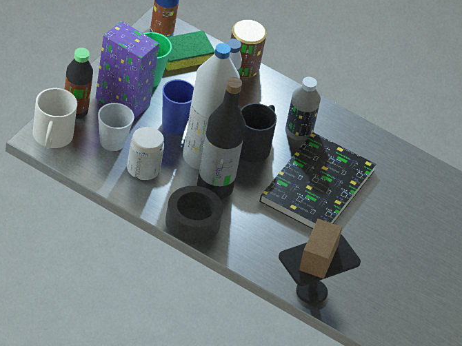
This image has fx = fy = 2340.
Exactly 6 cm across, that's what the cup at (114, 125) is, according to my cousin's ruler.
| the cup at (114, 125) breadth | 6 cm |
